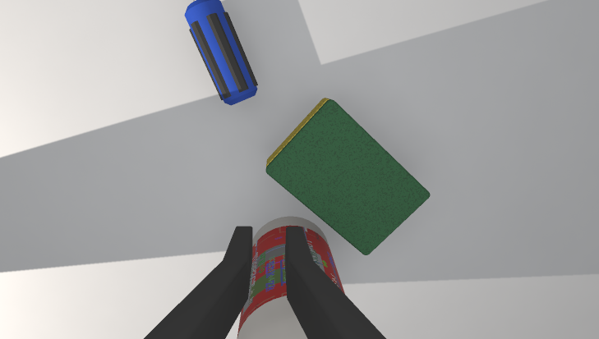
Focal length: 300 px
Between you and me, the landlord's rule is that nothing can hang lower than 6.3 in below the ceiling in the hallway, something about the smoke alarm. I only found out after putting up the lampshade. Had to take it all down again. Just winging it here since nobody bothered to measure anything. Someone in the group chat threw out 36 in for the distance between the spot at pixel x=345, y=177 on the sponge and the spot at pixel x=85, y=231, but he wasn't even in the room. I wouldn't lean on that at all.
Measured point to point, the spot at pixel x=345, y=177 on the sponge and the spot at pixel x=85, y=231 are 7 in apart.
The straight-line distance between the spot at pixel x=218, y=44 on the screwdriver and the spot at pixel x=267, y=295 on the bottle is 5 in.
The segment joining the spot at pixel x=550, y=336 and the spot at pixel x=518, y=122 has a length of 8 in.
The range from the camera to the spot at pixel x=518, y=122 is 9 in.
